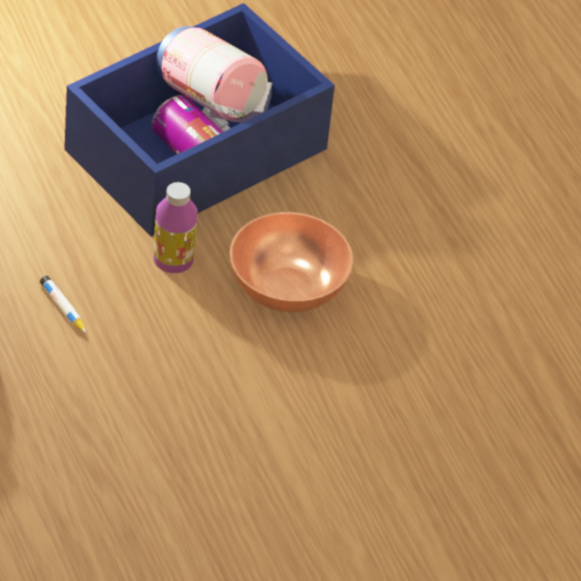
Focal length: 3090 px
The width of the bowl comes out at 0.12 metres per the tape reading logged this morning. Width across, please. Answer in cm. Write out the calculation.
Real span = 12.0 cm (your figure)
Answer: 12.0 cm
